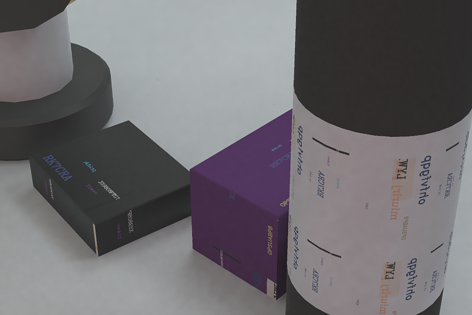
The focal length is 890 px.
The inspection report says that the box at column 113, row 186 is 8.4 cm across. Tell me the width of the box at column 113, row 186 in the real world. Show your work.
True span = 8.4 cm (as stated)
Answer: 8.4 cm
